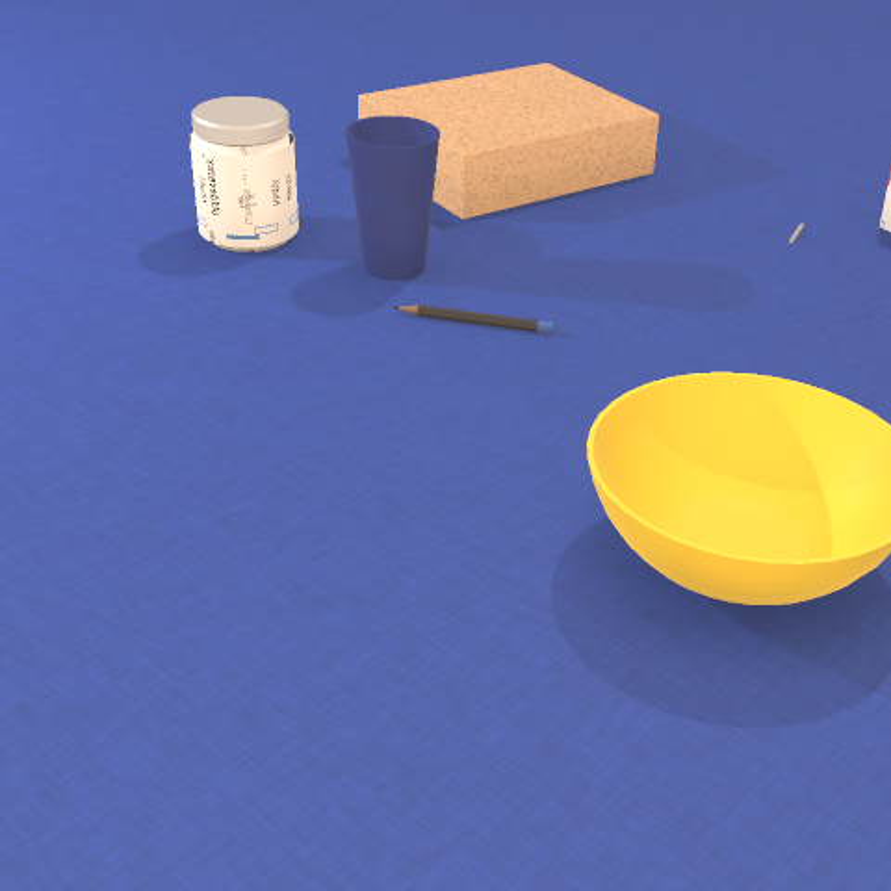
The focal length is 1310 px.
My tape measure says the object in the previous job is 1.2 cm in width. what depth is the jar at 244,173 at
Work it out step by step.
True span ≈ 7.1 cm
Edges: (193, 177), (293, 171)
Span in the image = √((293 - 193)² + (177 - 171)²) = 100 px
Depth = focal length × true span / span in the image = 1310 × 7.1 / 100 = 93.0 cm
